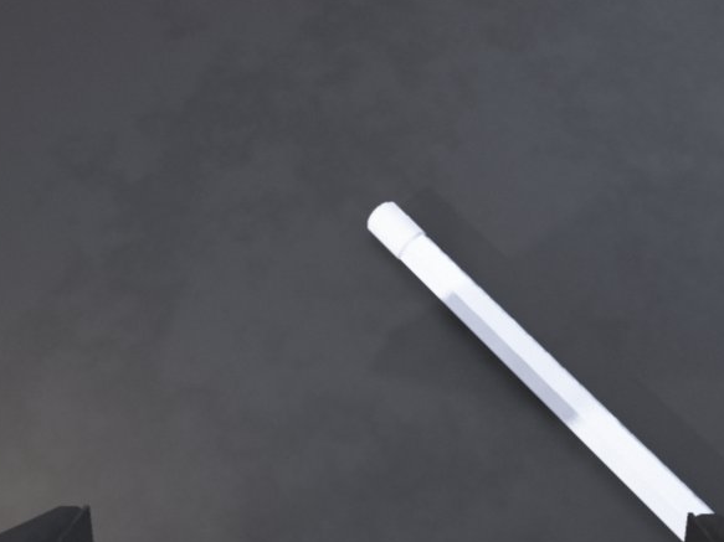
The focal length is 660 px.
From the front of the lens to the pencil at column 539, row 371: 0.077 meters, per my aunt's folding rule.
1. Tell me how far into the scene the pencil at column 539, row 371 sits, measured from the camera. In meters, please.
The depth of the pencil at column 539, row 371 is 0.077 meters.
